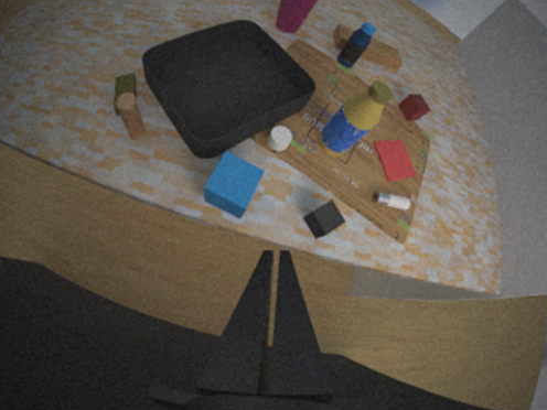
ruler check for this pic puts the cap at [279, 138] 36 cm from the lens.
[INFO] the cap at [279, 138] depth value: 36 cm
